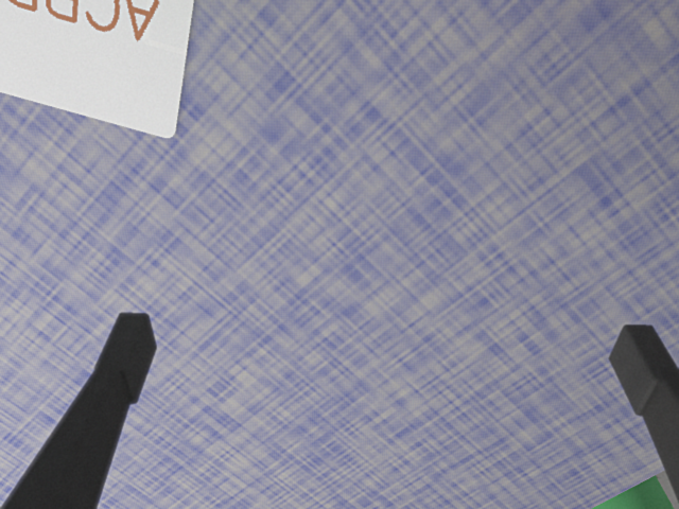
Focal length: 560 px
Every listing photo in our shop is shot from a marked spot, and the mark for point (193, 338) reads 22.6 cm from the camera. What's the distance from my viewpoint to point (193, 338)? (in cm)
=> Along the camera's viewing axis, point (193, 338) is 22.6 cm out.
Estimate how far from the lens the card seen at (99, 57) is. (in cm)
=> The distance from the camera to the card seen at (99, 57) is 17.9 cm.
